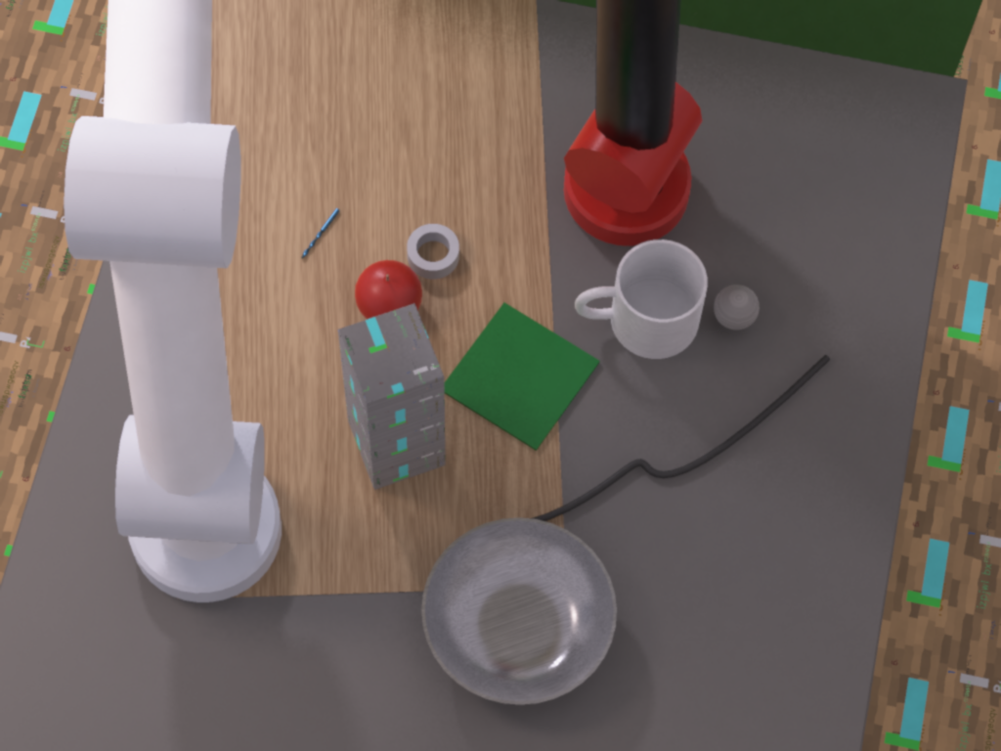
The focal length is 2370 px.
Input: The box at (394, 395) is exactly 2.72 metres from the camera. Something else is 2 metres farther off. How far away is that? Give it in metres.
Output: 4.72 metres
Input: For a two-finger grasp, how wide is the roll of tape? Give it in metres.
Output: Around 0.07 metres
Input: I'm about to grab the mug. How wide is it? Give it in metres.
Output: Around 0.13 metres
